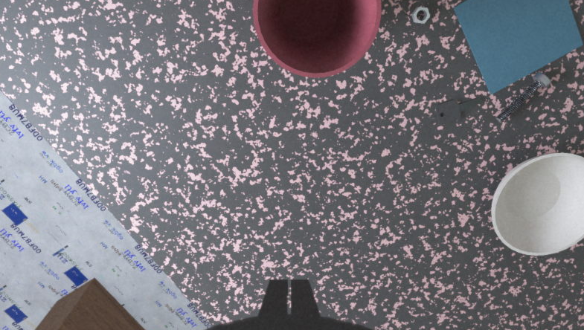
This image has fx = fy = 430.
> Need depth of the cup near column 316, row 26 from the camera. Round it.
Maybe 37 cm.
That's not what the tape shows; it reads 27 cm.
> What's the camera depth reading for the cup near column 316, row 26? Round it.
Using the given value, 27 cm.
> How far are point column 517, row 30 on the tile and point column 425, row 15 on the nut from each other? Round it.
Straight line: 6 cm.
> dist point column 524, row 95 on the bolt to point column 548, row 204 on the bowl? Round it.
9 cm
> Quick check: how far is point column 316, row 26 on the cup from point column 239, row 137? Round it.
Straight line: 9 cm.
